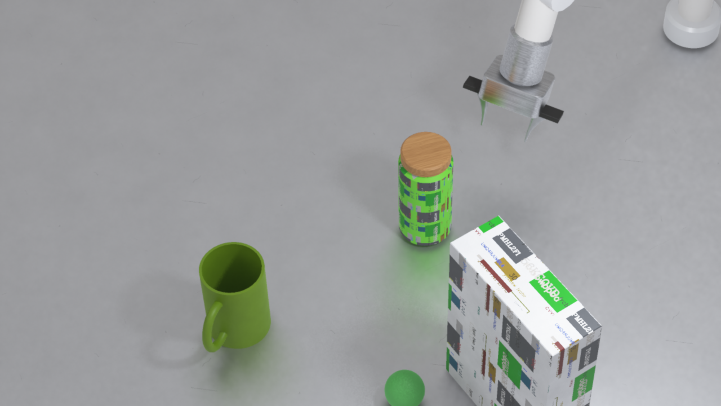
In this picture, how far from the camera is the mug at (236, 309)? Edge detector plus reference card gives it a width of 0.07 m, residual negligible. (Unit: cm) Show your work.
Physical size = 7.0 cm (as stated)
Edges: (203, 298), (267, 294)
Size in pixels = √((267 - 203)² + (298 - 294)²) = 64 px
Focal length ≈ 1660 px
Distance from the camera = focal length · physical size / size in pixels = 1660 · 7.0 / 64 = 181.6 cm
